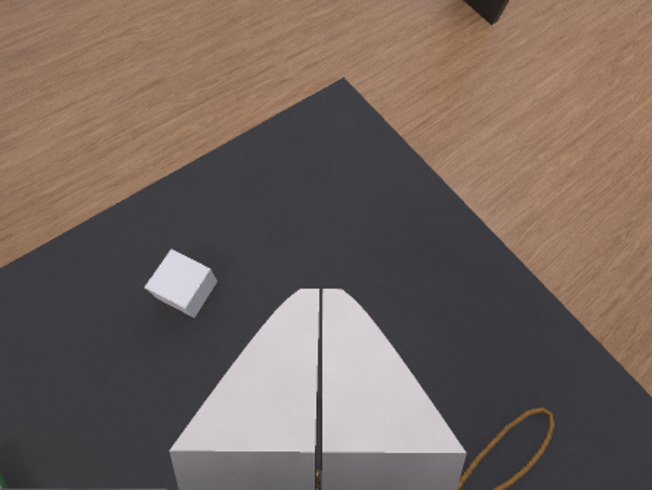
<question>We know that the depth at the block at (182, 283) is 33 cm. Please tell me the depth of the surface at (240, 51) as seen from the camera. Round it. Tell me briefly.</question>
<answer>The depth at the surface at (240, 51) is 149 cm.</answer>
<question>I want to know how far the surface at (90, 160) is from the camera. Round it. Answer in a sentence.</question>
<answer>Relative to the camera, the surface at (90, 160) sits at a depth of 126 cm.</answer>
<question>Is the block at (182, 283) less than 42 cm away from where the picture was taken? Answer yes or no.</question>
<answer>yes</answer>
